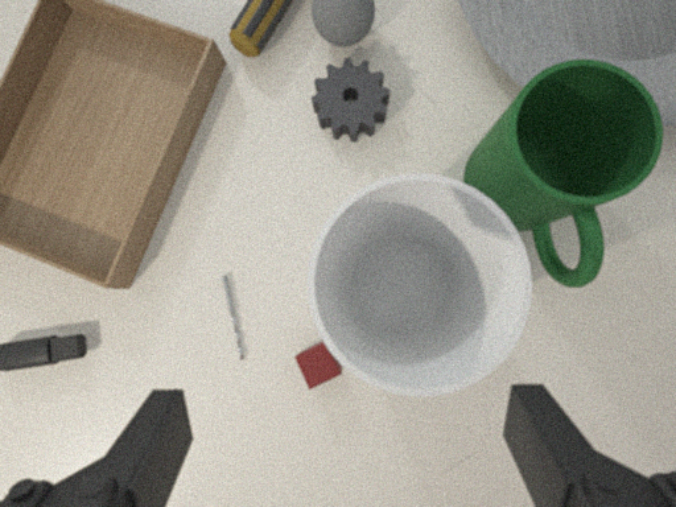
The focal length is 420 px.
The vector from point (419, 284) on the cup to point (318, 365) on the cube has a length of 3.1 in.
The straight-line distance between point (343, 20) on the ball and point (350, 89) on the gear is 1.5 in.
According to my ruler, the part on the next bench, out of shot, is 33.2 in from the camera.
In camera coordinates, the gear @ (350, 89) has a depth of 10.3 in.
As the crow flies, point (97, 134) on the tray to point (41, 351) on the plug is 5.6 in.
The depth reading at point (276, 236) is 10.6 in.
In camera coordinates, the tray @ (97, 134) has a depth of 11 in.
